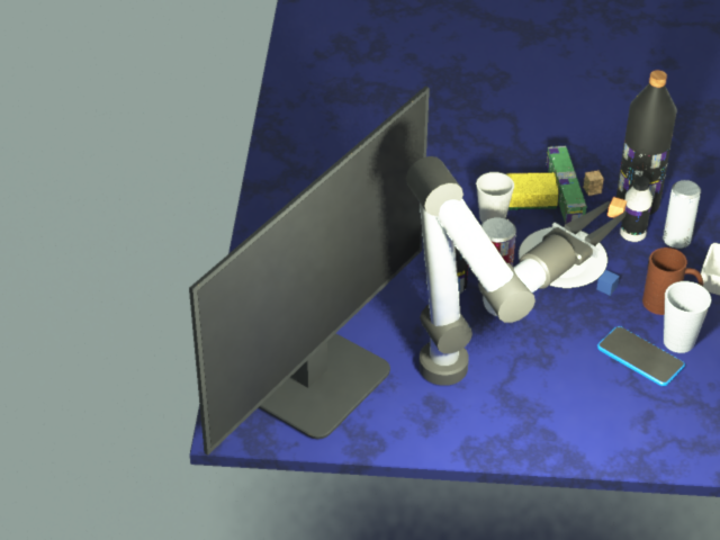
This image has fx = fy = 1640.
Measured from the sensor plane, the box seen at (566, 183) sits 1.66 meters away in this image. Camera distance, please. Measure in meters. 1.66 meters
